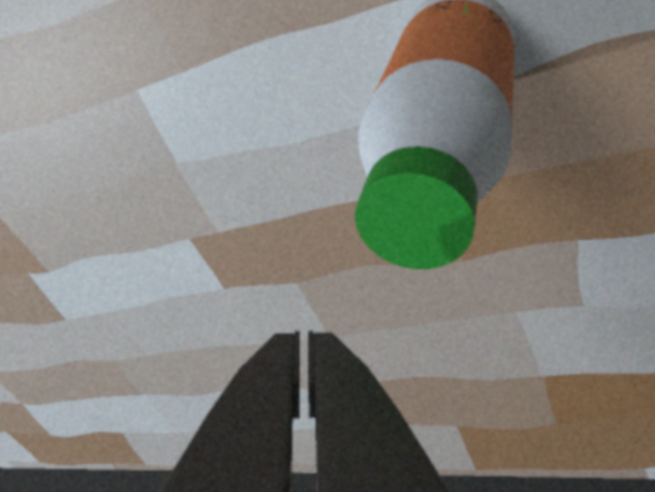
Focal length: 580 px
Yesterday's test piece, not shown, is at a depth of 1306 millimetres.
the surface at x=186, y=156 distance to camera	315 millimetres
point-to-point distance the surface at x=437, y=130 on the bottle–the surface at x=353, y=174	144 millimetres
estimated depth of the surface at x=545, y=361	341 millimetres
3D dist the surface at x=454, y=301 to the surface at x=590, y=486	1355 millimetres
